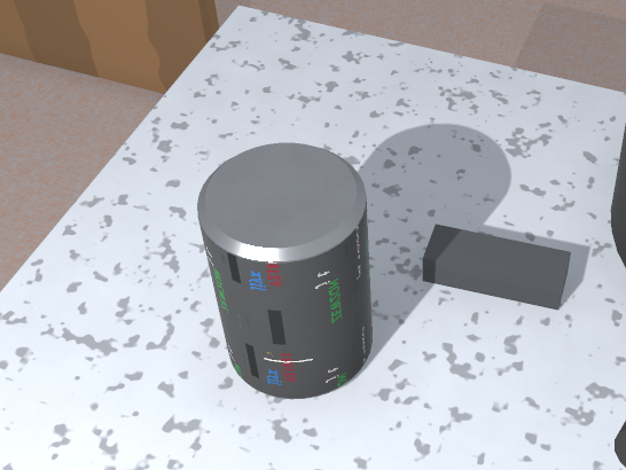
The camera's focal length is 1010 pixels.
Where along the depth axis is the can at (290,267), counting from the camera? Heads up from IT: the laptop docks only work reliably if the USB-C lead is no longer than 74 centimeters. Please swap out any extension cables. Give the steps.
Actual size ≈ 7.0 cm
Endpoints: (212, 274), (368, 267)
Apparent size = √((368 - 212)² + (274 - 267)²) = 156 px
Depth = focal length · actual size / apparent size = 1010 · 7.0 / 156 = 45.3 cm
